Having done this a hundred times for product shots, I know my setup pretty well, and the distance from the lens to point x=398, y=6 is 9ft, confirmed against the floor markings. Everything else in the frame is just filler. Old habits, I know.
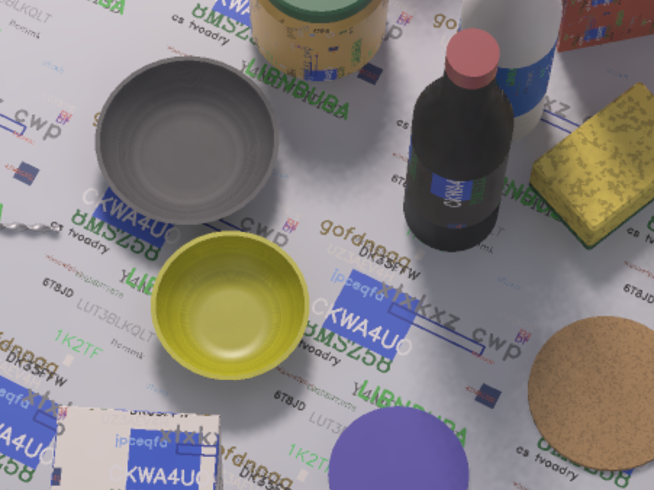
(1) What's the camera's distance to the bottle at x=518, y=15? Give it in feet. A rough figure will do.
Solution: about 8ft
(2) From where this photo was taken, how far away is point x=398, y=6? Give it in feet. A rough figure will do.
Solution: 9ft
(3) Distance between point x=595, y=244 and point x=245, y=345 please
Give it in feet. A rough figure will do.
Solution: about 1ft
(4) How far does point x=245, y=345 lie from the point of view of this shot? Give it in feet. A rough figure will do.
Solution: about 9ft
